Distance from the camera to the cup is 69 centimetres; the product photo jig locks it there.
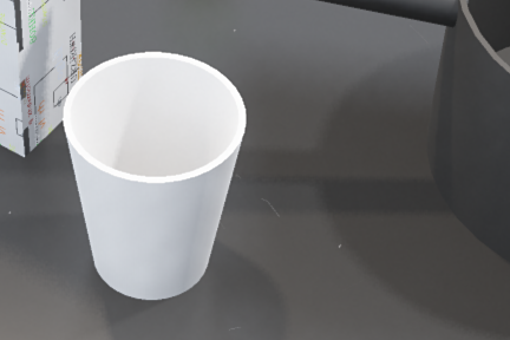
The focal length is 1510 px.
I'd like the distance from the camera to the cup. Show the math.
Depth: about 69.0 cm (your figure)
No estimate is needed, so the answer is 69.0 cm.
